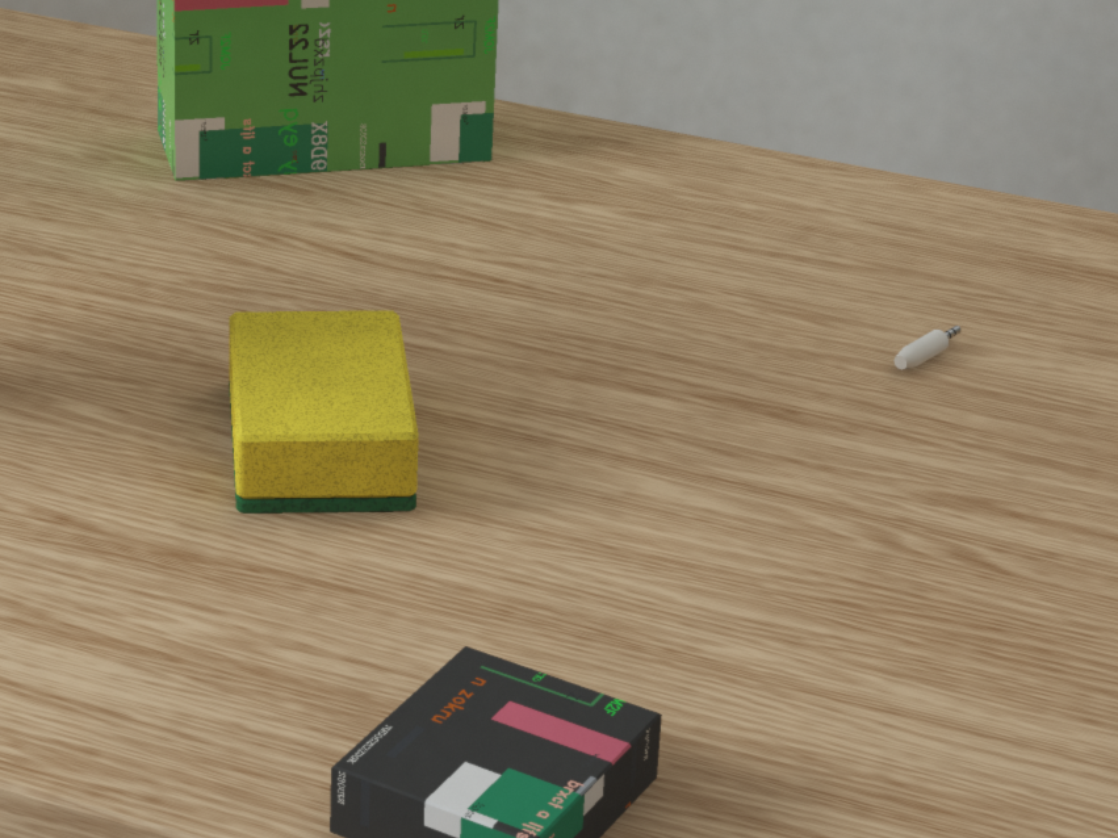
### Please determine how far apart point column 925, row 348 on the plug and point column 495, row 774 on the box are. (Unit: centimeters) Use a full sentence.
The Euclidean distance from point column 925, row 348 on the plug to point column 495, row 774 on the box measures 38.2 cm.

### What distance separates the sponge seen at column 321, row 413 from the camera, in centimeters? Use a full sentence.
The distance between the lens and the sponge seen at column 321, row 413 is 121.6 cm.

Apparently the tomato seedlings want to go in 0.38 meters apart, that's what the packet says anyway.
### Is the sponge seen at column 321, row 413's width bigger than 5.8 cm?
Yes.

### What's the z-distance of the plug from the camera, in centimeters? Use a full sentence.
The z-distance from the camera to the plug is 131.9 cm.

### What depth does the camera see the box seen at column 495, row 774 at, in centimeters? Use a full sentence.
The range from the camera to the box seen at column 495, row 774 is 102.2 cm.

